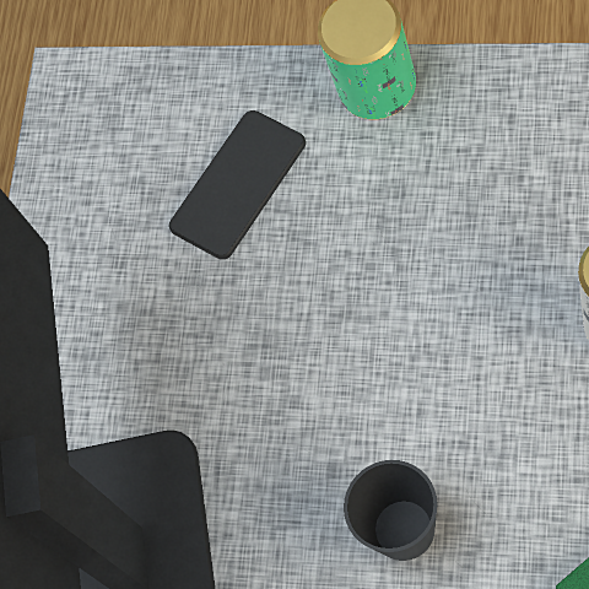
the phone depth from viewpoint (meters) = 1.51
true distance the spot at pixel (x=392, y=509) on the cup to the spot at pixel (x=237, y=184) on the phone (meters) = 0.34
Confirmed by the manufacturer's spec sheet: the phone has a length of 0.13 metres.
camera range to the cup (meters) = 1.28
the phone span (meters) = 0.13
